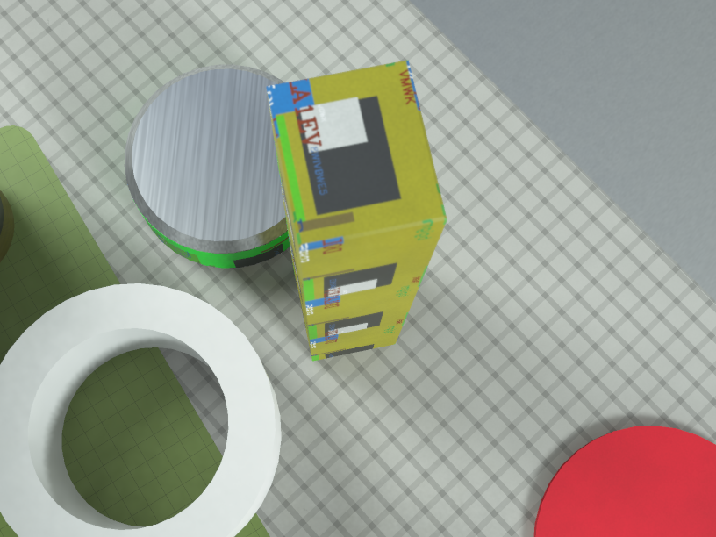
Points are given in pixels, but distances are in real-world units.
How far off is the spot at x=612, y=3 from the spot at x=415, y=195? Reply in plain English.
Straight line: 52.4 inches.
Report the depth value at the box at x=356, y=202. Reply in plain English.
Roughly 9.4 inches.
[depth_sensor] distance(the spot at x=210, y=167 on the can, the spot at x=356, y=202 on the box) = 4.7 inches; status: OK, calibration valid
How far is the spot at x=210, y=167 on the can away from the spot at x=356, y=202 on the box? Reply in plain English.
Using the given value, 4.7 inches.
